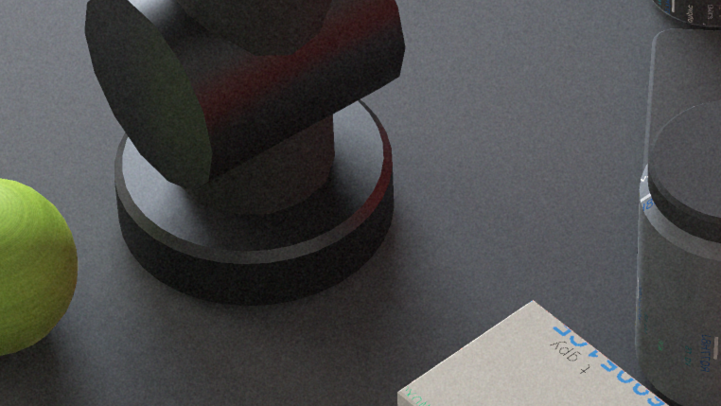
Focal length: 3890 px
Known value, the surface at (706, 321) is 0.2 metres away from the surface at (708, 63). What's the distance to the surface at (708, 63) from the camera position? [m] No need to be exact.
That's 1.6 metres.
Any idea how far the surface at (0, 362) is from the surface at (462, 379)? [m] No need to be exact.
Straight line: 0.4 metres.
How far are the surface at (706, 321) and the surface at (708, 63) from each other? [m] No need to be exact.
It's 0.2 metres, as stated.
